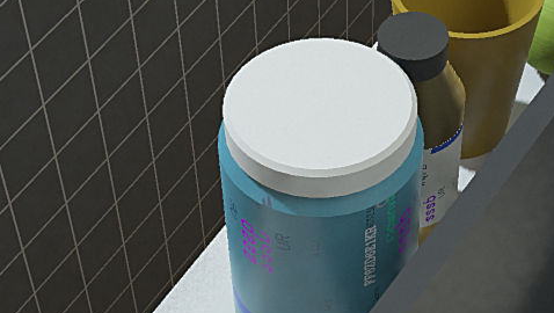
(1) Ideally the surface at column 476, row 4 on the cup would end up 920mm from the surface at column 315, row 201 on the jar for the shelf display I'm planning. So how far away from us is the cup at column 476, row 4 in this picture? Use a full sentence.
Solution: Seen from the camera, the cup at column 476, row 4 lies at a depth of 699mm.
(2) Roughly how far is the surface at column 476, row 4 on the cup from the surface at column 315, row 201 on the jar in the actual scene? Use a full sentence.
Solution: In the real scene, the surface at column 476, row 4 on the cup and the surface at column 315, row 201 on the jar are separated by 224mm, point to point.
